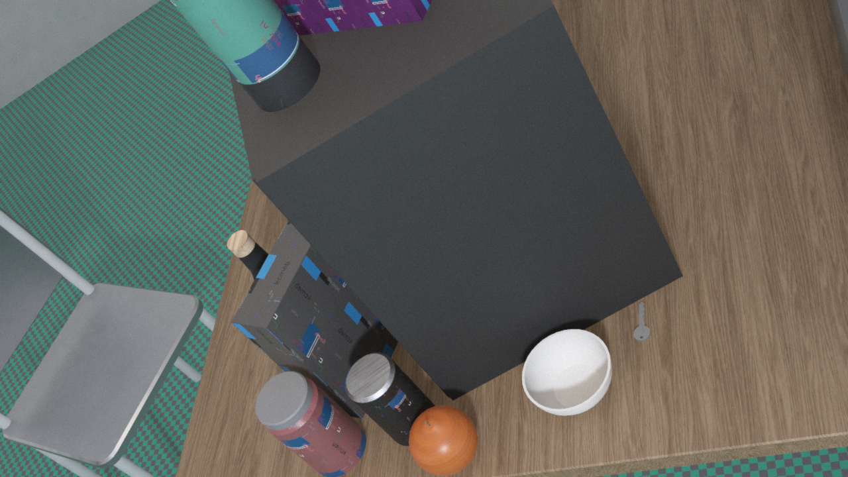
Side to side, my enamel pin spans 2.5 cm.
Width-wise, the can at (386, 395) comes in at 6.3 cm.
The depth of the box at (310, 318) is 118.4 cm.
